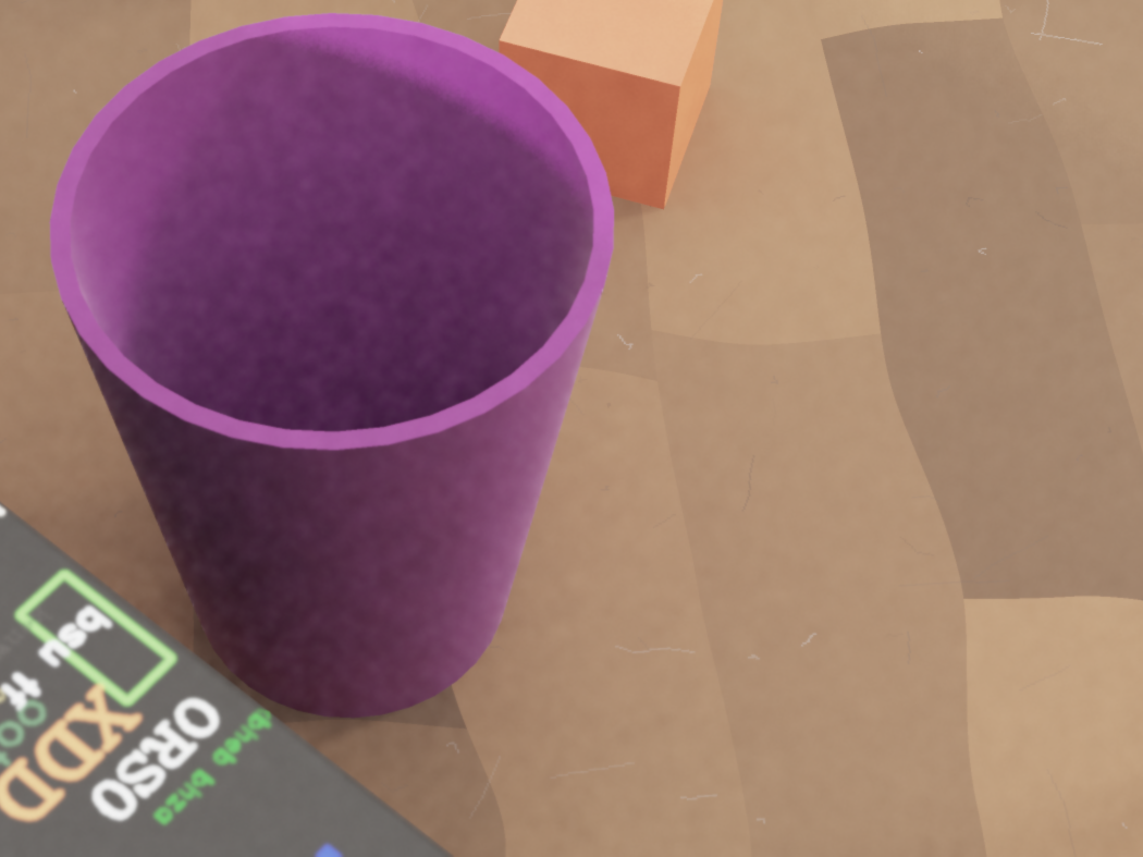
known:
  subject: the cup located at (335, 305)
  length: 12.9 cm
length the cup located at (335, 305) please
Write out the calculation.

Physical size = 12.9 cm (from the question)
No estimate is needed, so the answer is 12.9 cm.
